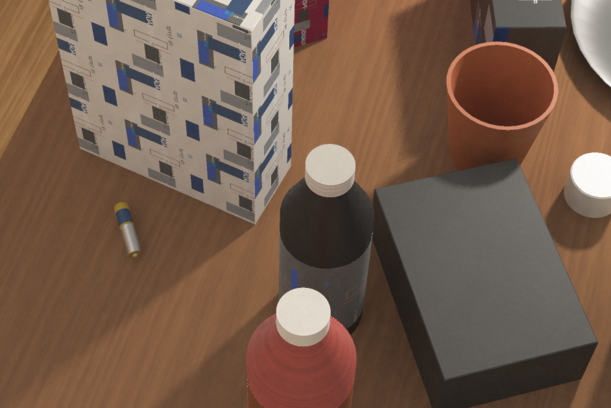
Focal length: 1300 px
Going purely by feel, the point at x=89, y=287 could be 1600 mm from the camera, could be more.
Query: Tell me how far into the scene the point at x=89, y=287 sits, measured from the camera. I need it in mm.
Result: 931 mm
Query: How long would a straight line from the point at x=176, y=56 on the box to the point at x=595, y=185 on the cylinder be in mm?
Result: 329 mm
